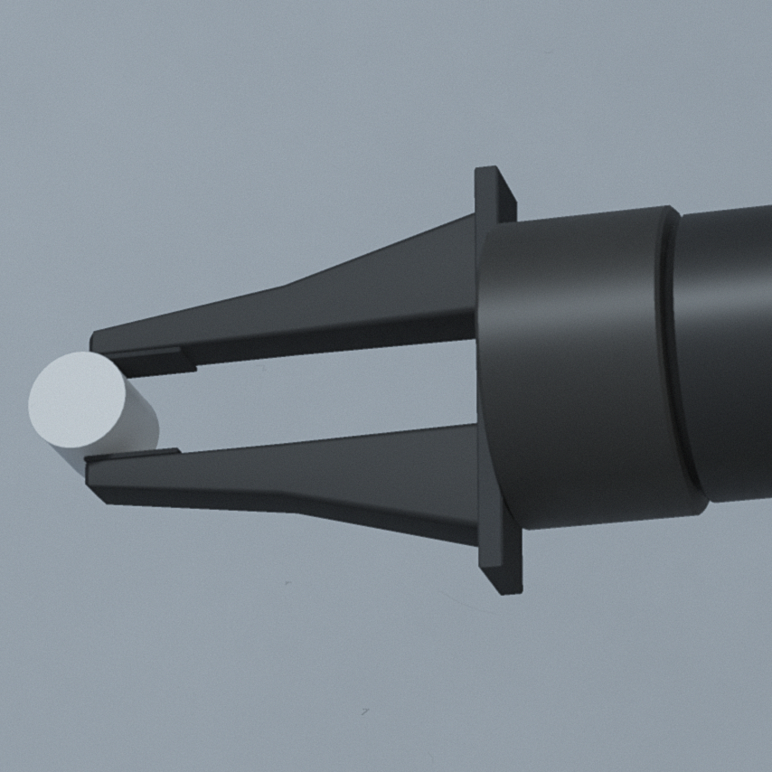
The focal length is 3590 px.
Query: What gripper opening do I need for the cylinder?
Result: 28 millimeters
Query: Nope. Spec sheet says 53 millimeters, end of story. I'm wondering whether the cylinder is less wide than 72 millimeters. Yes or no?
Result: yes
